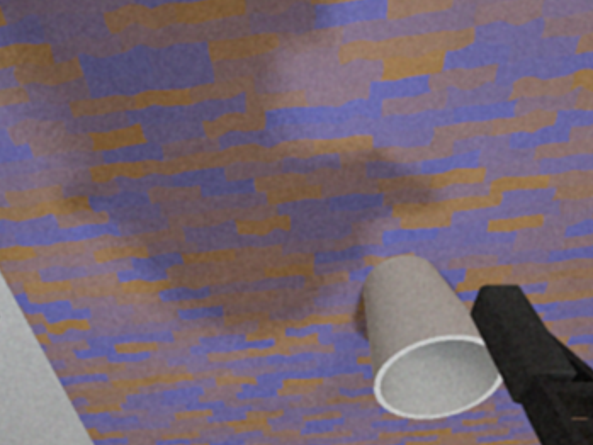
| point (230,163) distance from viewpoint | 26.3 cm. |
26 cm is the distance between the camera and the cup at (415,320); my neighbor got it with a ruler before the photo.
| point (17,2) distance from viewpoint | 21.3 cm. |
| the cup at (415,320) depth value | 26 cm. |
